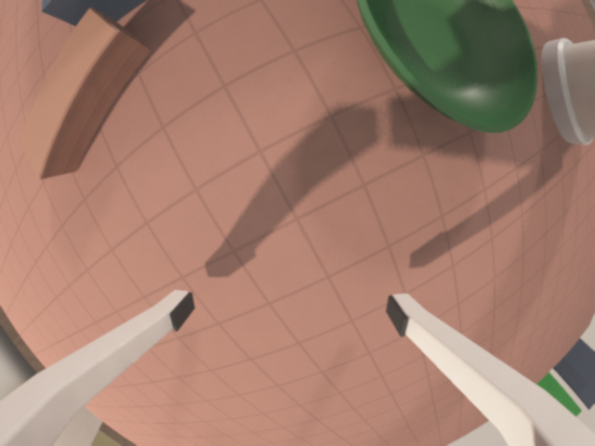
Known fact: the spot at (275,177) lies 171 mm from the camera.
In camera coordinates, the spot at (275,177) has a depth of 171 mm.
